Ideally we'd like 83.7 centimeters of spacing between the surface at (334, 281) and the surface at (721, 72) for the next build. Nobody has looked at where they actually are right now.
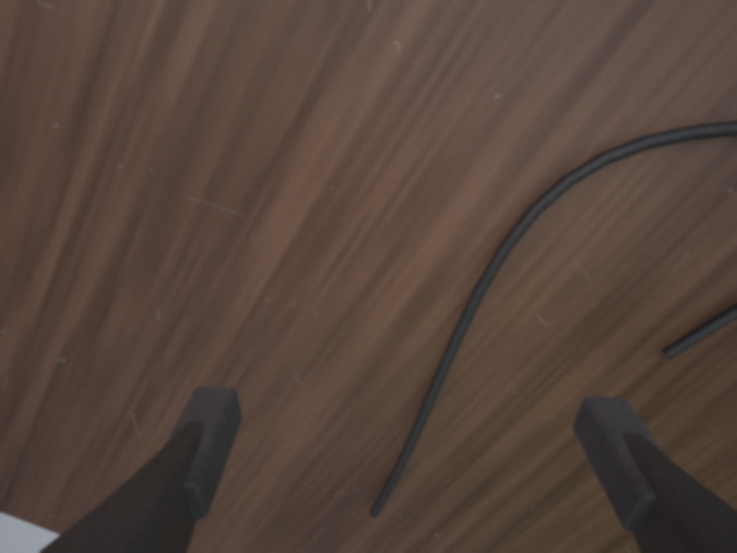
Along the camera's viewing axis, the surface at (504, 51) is 11.3 centimeters out.
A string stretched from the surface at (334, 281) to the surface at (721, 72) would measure 12.9 centimeters.
